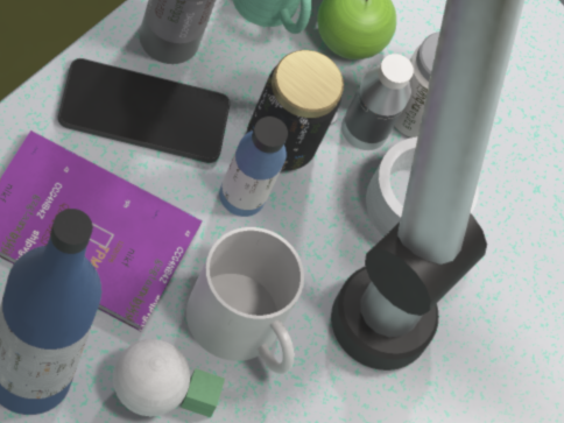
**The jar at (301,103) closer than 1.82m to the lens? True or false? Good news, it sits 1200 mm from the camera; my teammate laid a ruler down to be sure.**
true

